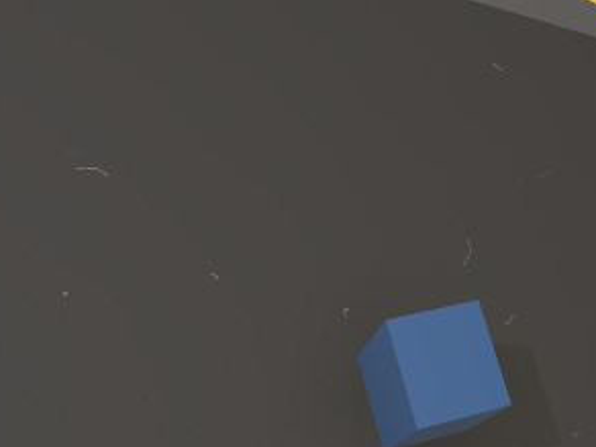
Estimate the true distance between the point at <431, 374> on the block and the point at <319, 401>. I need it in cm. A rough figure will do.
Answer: Approximately 6cm.
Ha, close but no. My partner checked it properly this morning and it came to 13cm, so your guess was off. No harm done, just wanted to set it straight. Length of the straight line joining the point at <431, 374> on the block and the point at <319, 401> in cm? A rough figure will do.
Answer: 13cm.
